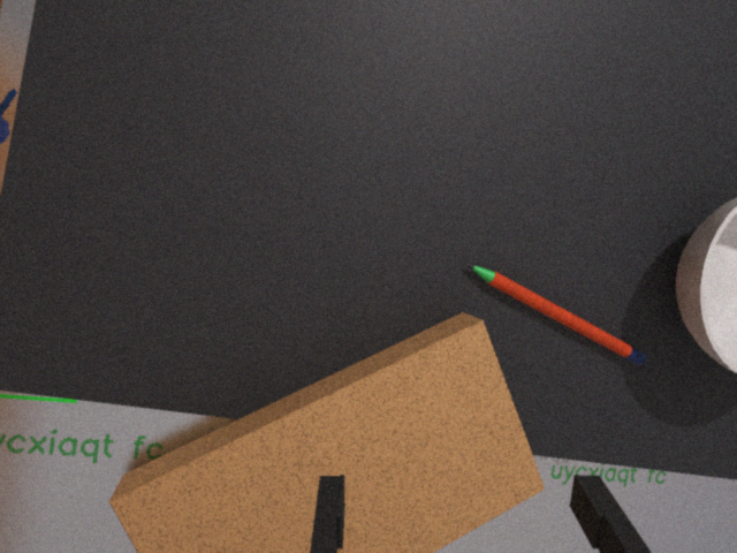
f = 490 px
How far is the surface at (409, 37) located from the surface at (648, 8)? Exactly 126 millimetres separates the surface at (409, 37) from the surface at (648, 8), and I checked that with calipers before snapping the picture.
It comes to 126 millimetres.
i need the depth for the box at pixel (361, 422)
The depth is 202 millimetres.
